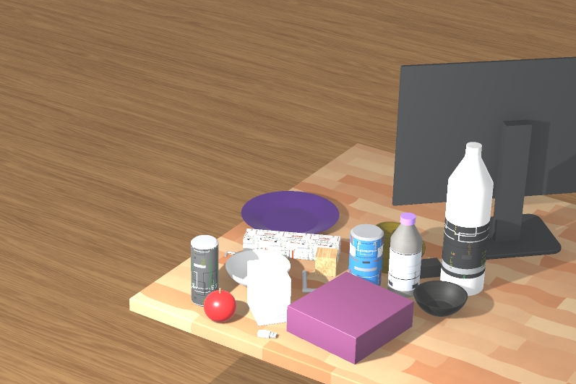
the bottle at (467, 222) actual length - 0.3 m
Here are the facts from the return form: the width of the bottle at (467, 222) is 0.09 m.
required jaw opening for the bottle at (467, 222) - 0.09 m
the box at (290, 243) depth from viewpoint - 2.99 m
